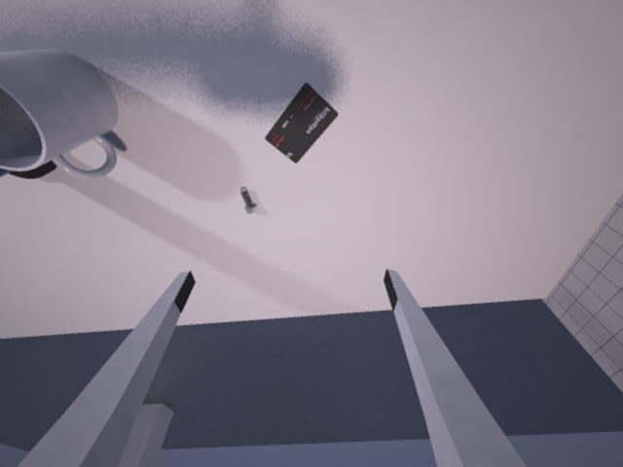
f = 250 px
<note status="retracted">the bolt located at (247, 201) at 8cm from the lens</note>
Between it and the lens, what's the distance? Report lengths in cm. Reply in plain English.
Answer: Depth: 38cm.
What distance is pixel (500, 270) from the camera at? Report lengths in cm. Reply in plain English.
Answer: Roughly 49.4cm.
